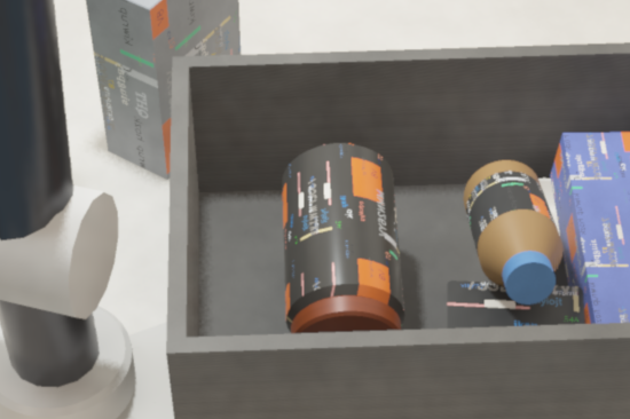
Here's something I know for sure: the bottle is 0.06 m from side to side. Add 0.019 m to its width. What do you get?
0.079 m
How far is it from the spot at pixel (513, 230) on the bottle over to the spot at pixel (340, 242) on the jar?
0.13 m
